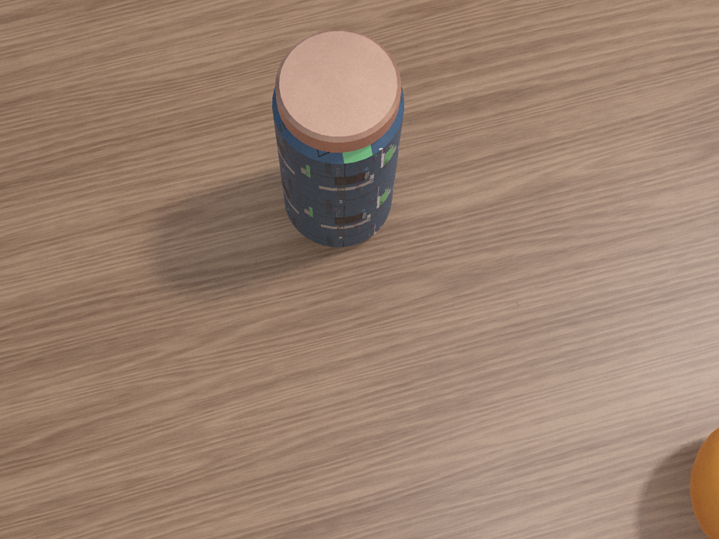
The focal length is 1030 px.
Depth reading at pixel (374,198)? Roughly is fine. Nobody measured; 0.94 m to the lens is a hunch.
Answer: about 0.54 m
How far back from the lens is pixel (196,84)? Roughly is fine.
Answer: about 0.64 m
